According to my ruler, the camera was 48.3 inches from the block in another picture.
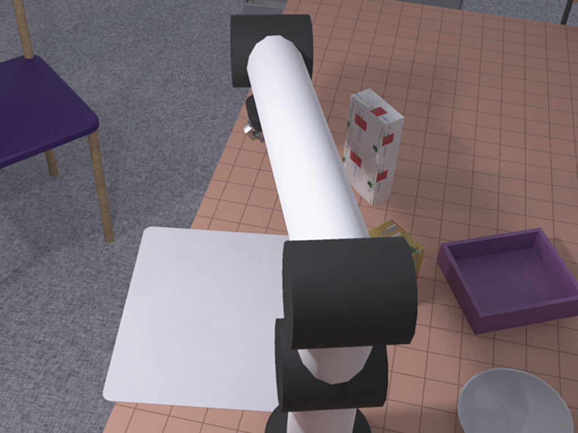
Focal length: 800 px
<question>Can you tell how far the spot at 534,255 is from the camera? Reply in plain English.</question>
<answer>I'd say 51.6 inches.</answer>
